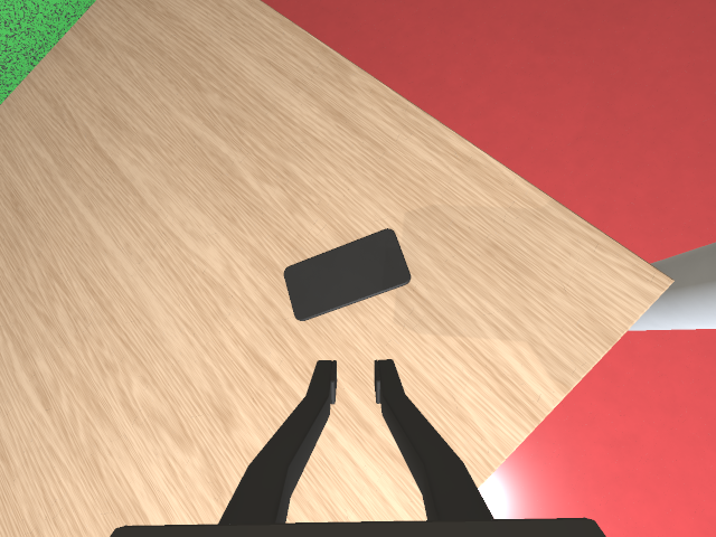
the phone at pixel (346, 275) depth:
14.6 inches
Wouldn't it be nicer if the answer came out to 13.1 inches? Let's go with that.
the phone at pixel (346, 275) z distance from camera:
14.6 inches
